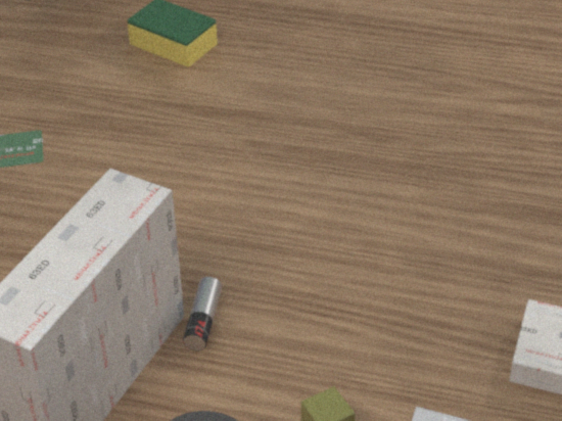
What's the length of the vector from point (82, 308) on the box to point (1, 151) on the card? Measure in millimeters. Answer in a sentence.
As the crow flies, point (82, 308) on the box to point (1, 151) on the card is 402 millimetres.
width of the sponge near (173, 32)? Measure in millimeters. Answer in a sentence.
Width-wise, the sponge near (173, 32) comes in at 64 millimetres.
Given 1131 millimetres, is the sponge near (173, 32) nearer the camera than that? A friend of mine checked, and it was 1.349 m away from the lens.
No
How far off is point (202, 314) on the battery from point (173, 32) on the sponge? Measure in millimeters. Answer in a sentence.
The distance from point (173, 32) on the sponge to point (202, 314) on the battery is 419 millimetres.
